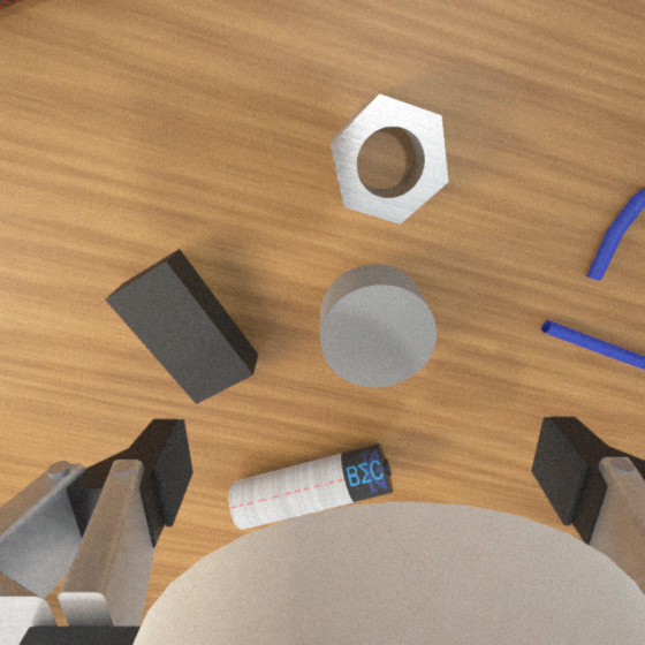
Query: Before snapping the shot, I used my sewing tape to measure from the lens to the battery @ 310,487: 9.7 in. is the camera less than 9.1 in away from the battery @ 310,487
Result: No
